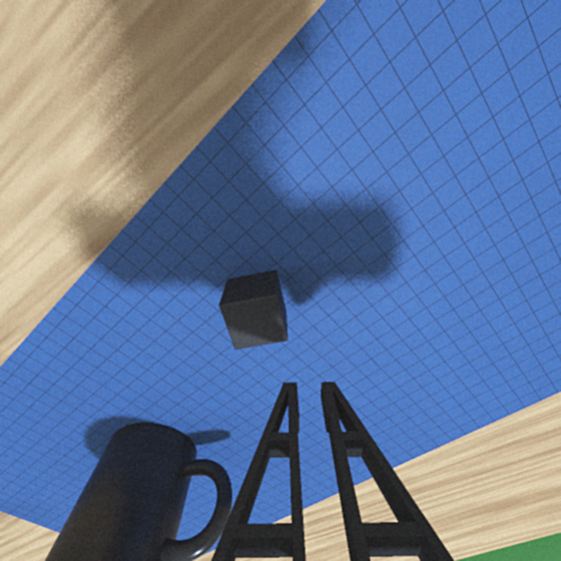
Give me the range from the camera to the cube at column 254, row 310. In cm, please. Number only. 13
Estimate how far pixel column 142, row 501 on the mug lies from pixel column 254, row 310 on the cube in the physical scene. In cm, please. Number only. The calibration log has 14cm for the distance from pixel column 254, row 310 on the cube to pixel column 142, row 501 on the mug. 14
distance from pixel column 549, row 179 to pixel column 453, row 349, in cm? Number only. 10.2
